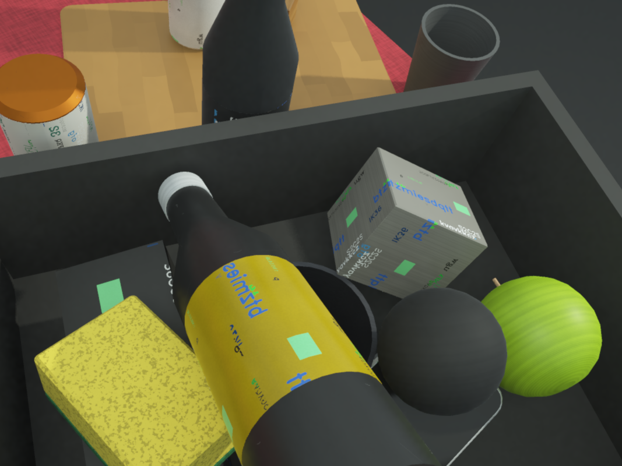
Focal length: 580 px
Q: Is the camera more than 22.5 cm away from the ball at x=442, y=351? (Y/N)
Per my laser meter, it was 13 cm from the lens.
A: N
